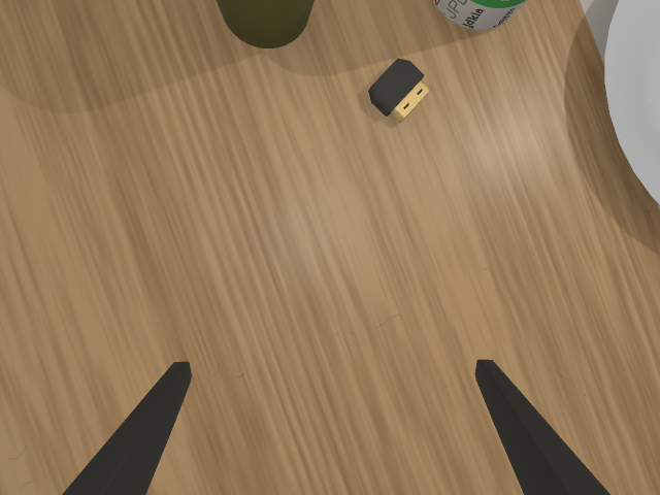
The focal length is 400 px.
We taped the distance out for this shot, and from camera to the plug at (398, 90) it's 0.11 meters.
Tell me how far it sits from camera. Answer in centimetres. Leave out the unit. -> 11
